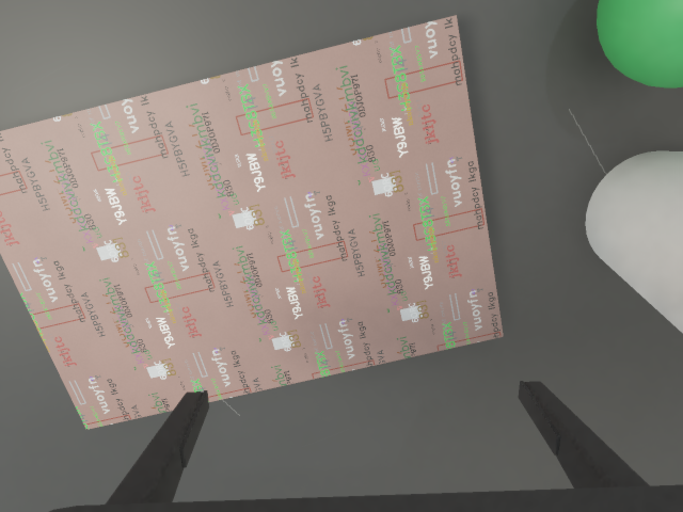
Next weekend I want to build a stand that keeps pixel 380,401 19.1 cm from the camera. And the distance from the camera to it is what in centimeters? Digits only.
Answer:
25.7
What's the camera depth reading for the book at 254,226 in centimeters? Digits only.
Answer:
21.2
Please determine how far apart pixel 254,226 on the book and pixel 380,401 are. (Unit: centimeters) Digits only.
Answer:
11.4
